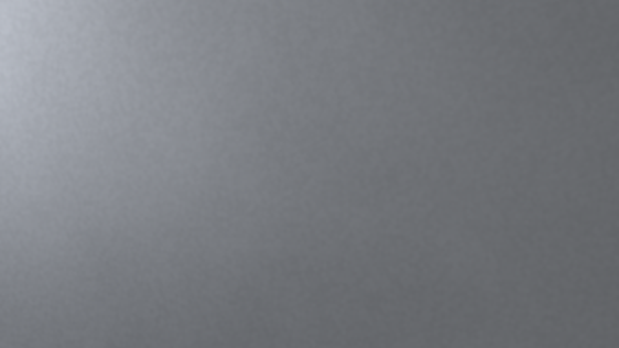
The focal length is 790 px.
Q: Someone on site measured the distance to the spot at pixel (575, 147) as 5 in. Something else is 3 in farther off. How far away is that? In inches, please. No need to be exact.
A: 8 in
